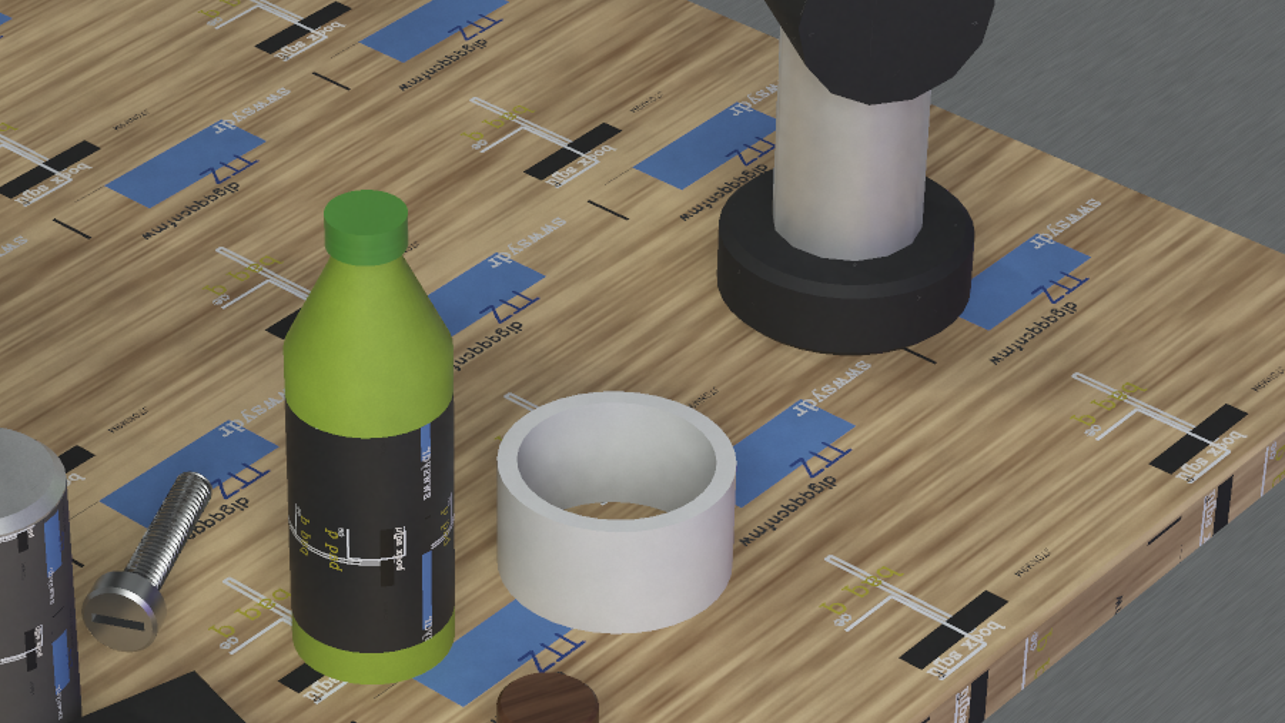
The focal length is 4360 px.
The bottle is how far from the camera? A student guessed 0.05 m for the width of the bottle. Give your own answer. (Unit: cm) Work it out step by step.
True size ≈ 6.1 cm
Edge pixels: (286, 437), (453, 436)
Apparent size = √((453 - 286)² + (437 - 436)²) = 167 px
Depth = focal length × true size / apparent size = 4360 × 6.1 / 167 = 159.3 cm
